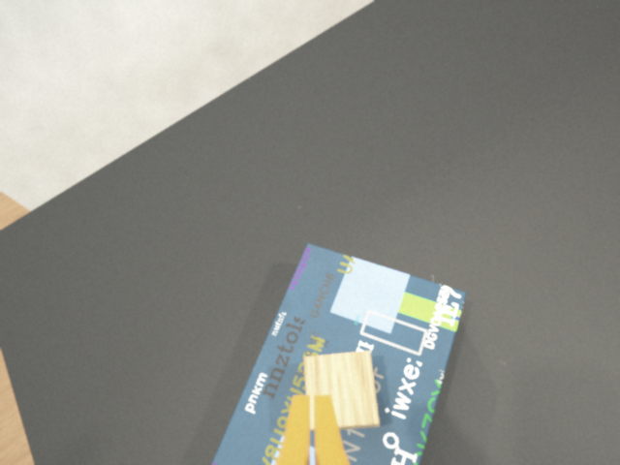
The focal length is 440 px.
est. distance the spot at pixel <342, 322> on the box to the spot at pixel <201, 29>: 49.4 cm
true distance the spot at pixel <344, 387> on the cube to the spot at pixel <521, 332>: 16.1 cm
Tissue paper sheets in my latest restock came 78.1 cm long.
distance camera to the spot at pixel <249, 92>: 47.6 cm
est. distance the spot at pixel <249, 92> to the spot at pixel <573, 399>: 40.4 cm
